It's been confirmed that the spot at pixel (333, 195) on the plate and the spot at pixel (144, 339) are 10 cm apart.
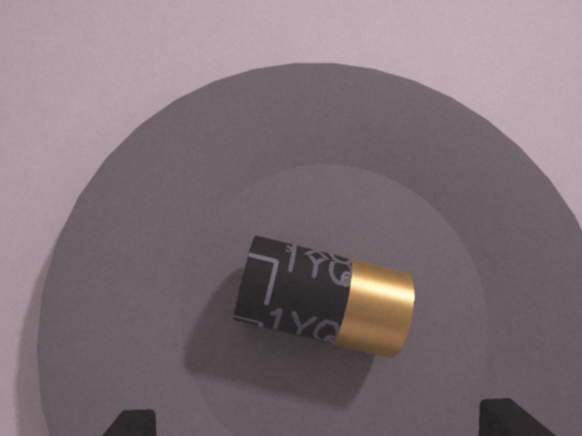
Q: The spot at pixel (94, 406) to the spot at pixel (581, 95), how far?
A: ~27.9 cm
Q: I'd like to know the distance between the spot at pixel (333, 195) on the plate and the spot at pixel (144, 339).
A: 10 cm
